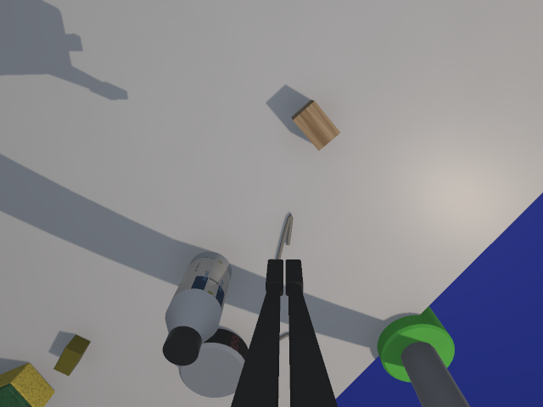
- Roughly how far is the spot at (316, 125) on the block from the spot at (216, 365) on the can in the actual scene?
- 304 millimeters
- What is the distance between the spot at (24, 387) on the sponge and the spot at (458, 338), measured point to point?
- 1532 millimeters
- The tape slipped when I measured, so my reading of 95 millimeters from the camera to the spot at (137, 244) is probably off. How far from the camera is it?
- 394 millimeters
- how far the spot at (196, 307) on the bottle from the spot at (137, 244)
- 135 millimeters
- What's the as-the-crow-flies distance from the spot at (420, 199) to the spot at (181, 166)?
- 263 millimeters
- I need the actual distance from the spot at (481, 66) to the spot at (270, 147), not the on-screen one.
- 220 millimeters
